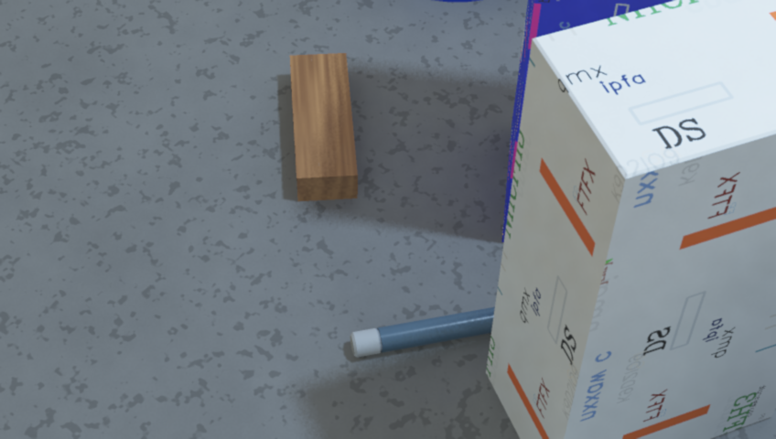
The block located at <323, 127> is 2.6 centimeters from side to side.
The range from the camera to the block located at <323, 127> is 60.5 centimeters.
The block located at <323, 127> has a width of 2.6 centimeters.
